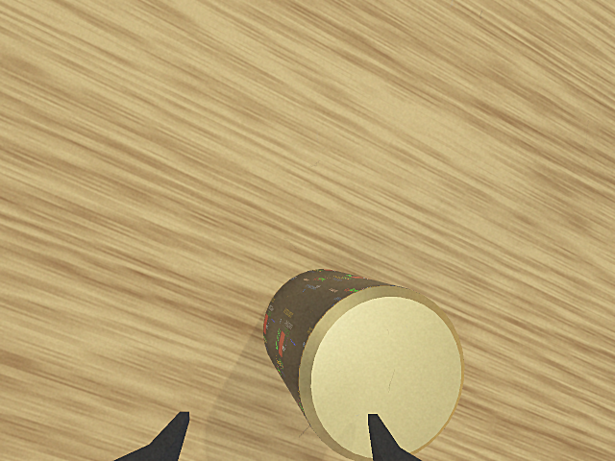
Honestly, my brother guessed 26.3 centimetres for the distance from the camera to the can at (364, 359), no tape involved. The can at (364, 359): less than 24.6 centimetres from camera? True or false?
True.

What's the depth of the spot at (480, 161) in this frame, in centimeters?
32.6 centimetres.

